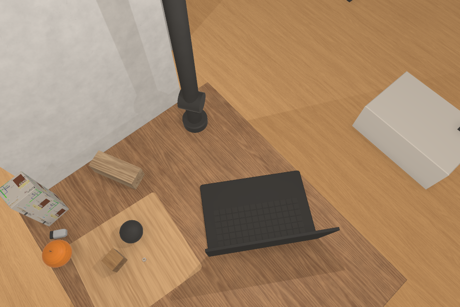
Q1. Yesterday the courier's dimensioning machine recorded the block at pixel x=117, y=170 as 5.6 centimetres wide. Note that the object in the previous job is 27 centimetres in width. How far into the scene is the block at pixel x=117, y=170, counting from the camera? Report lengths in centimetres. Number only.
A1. 88.7

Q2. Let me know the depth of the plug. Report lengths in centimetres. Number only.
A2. 84.5

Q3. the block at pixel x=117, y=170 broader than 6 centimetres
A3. no

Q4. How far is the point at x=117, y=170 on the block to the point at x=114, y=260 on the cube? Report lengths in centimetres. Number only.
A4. 23.2

